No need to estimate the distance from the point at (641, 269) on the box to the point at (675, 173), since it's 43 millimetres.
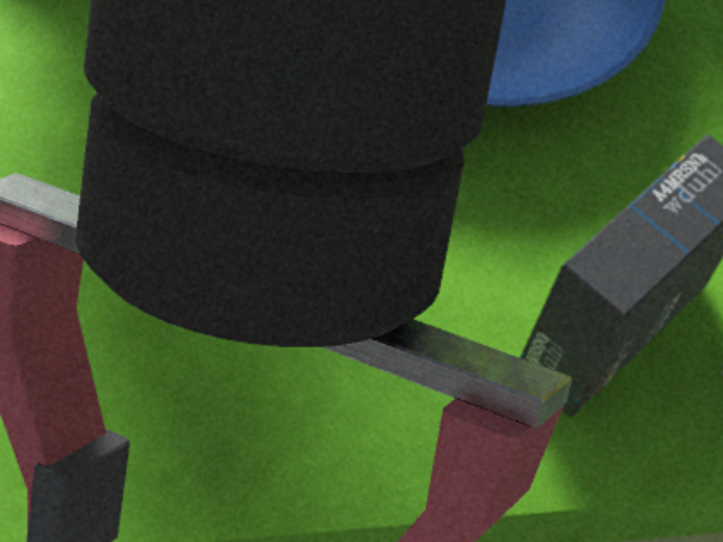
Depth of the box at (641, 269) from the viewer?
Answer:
The camera is 606 millimetres from the box at (641, 269).
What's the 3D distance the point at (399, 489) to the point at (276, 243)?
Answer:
It comes to 323 millimetres.
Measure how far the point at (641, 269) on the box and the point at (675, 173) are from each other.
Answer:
It comes to 43 millimetres.
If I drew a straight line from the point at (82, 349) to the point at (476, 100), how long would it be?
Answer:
I get 115 millimetres.
